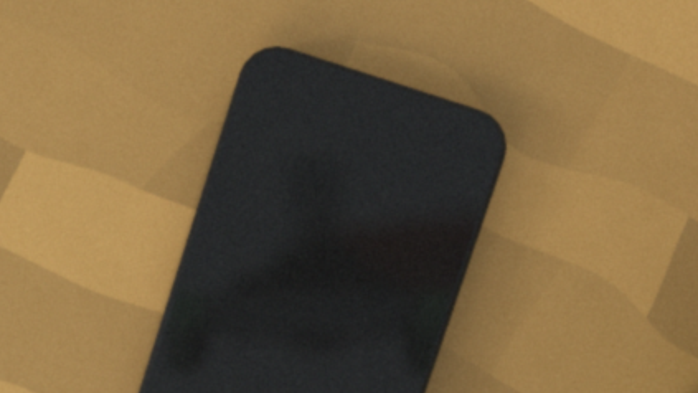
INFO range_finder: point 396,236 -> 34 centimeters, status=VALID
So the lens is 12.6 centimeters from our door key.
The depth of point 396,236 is 34 centimeters.
